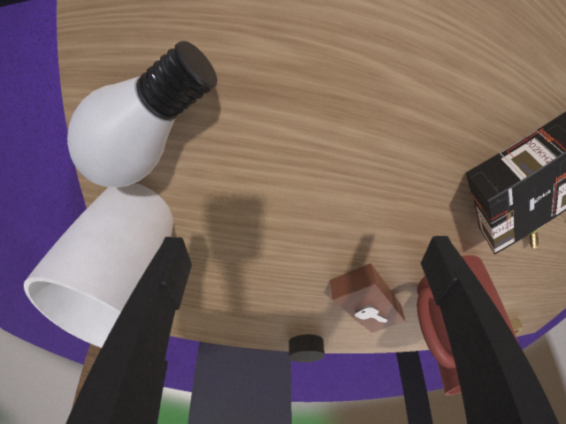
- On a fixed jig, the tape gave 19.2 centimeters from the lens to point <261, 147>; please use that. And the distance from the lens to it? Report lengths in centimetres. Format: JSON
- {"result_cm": 19.2}
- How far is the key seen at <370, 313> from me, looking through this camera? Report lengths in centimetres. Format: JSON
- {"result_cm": 29}
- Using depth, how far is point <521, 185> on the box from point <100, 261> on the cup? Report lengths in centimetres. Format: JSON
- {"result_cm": 29.2}
